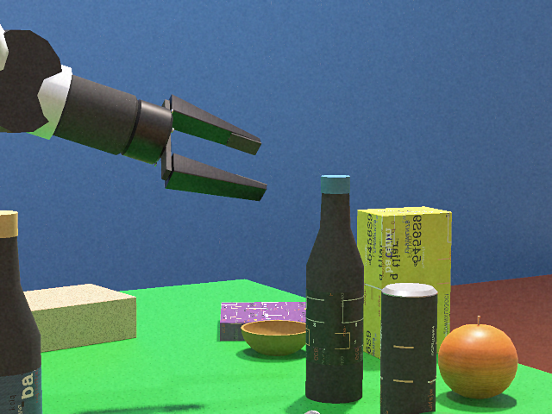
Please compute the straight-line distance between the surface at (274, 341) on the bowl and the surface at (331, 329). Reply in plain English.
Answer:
19.8 cm
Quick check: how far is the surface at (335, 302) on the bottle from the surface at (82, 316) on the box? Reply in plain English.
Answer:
Just about 39.8 cm.
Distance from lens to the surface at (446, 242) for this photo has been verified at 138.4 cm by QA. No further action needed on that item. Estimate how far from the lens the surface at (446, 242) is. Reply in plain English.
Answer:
That's given as 138.4 cm.
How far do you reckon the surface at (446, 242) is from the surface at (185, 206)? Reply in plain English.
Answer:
I get 360 cm.
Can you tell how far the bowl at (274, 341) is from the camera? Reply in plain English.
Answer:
It's 135.8 cm away.
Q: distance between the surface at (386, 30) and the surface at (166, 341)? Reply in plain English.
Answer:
Straight line: 409.7 cm.
